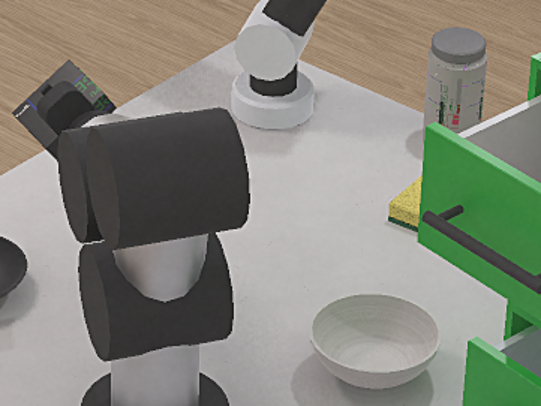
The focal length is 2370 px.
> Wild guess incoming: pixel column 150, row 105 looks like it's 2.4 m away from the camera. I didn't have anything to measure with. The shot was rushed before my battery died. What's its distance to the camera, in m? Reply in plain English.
About 2.8 m from the camera.
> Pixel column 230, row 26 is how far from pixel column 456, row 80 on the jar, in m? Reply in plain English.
Estimated: 1.9 m.
